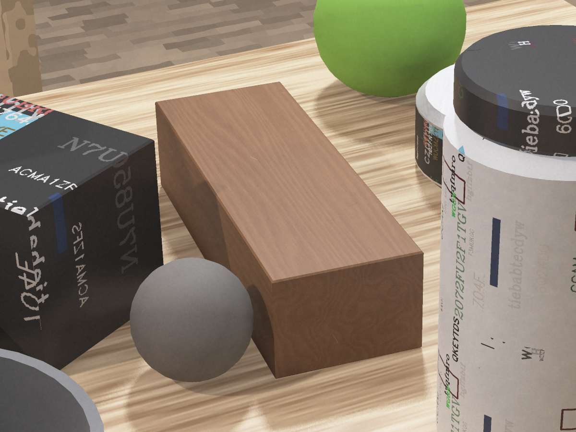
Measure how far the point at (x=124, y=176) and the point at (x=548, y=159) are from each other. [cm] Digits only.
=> 18
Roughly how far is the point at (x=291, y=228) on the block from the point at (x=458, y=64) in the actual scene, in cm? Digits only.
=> 12.7
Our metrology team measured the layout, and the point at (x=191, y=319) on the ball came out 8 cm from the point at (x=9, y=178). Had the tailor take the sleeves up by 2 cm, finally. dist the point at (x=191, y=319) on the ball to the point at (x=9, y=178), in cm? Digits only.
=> 8
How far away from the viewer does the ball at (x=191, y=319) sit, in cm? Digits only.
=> 50.7
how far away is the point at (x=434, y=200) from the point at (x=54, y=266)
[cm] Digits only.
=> 18.3
